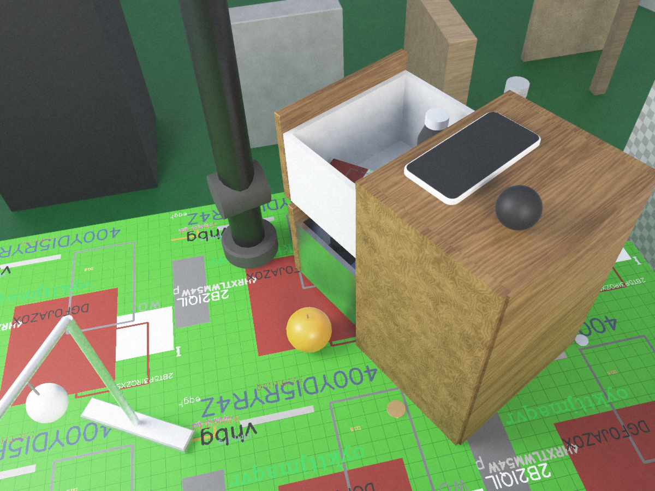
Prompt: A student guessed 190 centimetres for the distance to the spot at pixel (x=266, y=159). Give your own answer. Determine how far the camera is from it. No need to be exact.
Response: 237 centimetres

